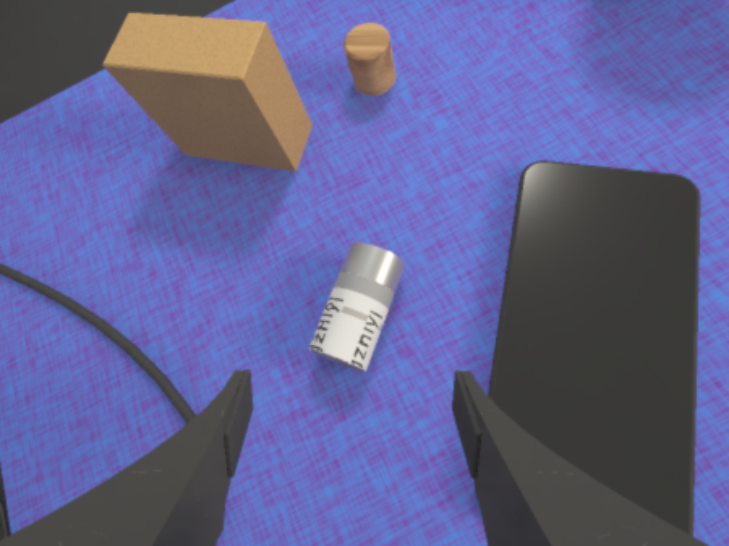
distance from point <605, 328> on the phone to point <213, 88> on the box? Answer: Approximately 188 mm.
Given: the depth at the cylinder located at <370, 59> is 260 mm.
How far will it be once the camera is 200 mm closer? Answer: 60 mm.
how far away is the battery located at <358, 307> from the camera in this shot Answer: Approximately 223 mm.
